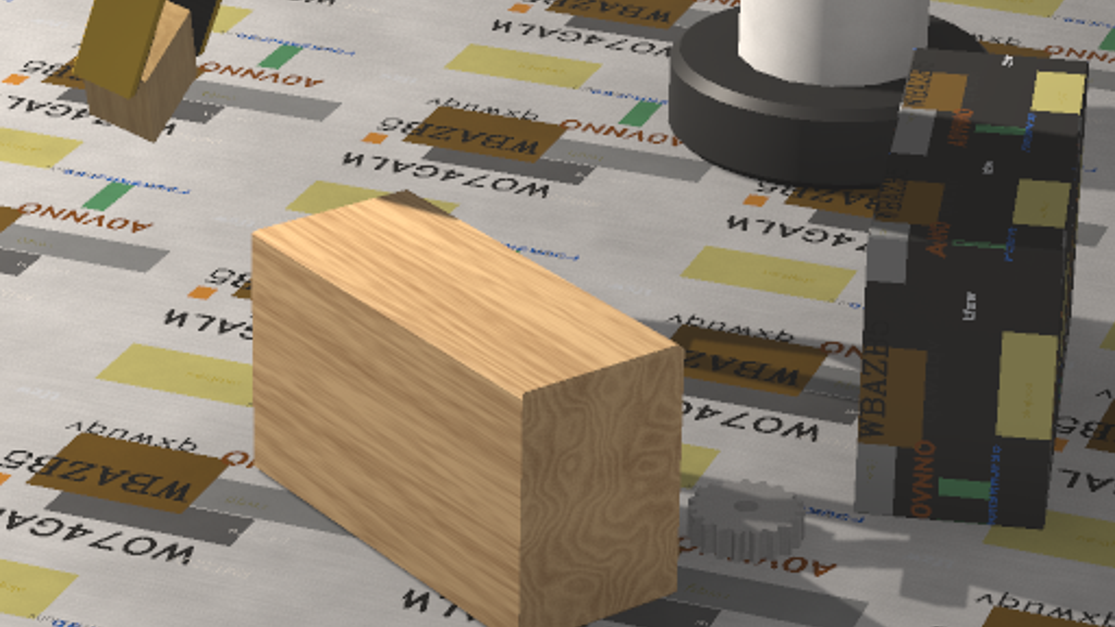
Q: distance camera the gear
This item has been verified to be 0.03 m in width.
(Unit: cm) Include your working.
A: Actual size ≈ 3.0 cm (from the question)
Edges: (687, 521), (804, 521)
Size in the image = 804 − 687 = 117 px
Focal length ≈ 4100 px
Distance = focal length × actual size ÷ size in the image = 4100 × 3.0 ÷ 117 = 105.1 cm
